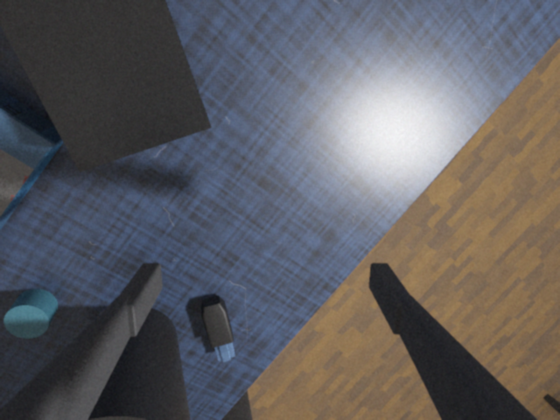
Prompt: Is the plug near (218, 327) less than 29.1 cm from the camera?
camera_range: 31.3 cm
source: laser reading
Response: No

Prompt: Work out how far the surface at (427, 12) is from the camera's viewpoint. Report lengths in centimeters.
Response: Measured from the camera, the surface at (427, 12) is 27.5 cm away.

